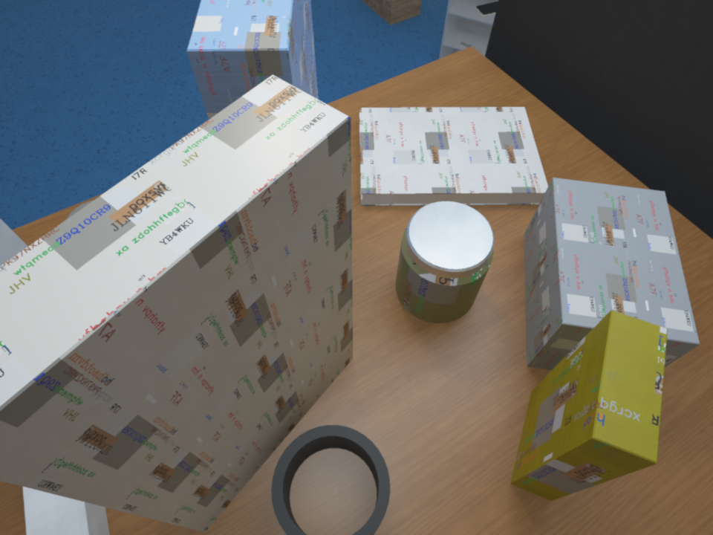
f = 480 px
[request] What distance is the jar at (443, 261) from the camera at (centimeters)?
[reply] Its depth is about 42 cm.
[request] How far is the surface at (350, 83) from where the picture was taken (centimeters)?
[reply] Around 214 cm.
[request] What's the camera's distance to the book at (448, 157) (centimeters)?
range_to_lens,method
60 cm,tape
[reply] Based on your figure, 60 cm.
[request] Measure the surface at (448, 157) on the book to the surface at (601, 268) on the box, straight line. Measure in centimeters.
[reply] Straight line: 25 cm.
